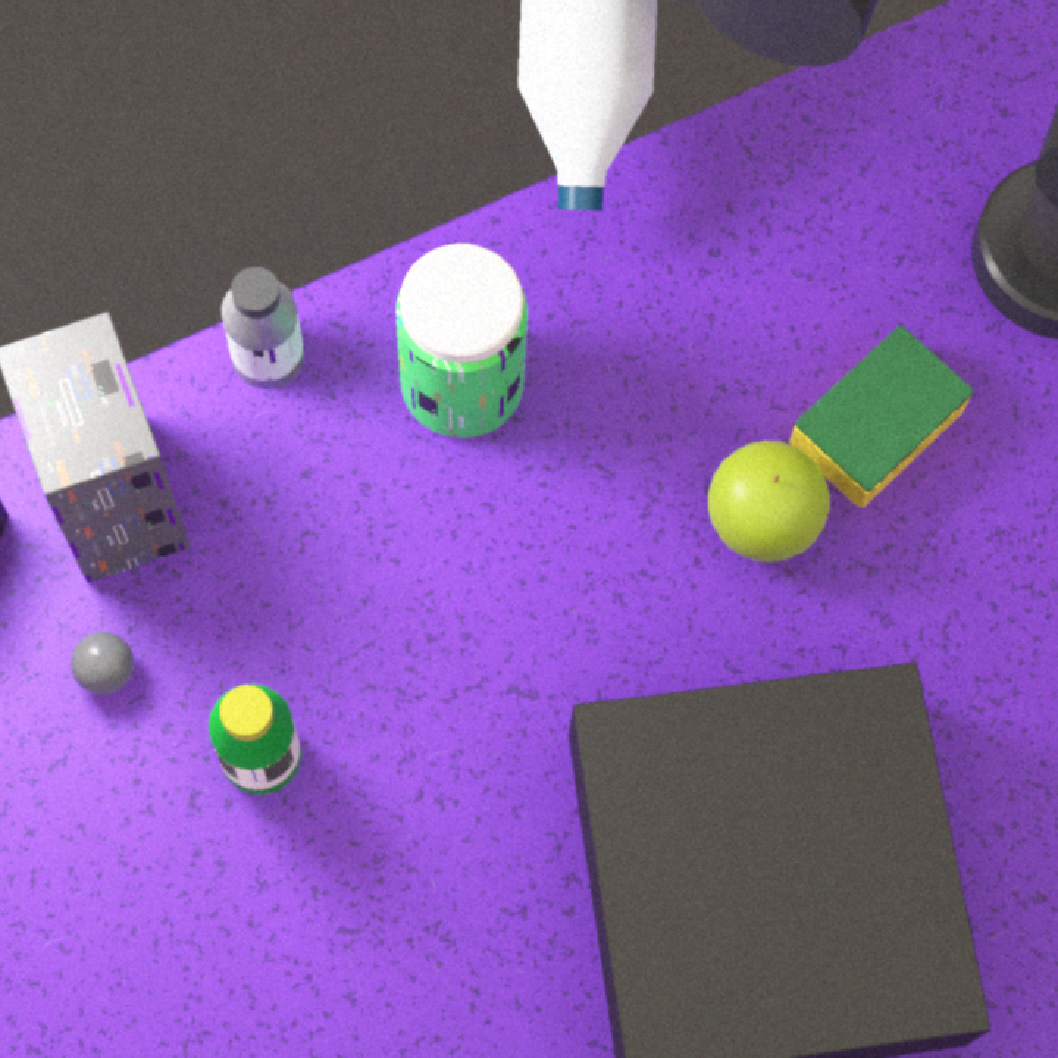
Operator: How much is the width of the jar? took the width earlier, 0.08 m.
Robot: 0.08 m
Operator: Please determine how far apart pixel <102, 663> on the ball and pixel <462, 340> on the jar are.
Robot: about 0.31 m
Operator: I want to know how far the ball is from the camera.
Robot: about 1.46 m
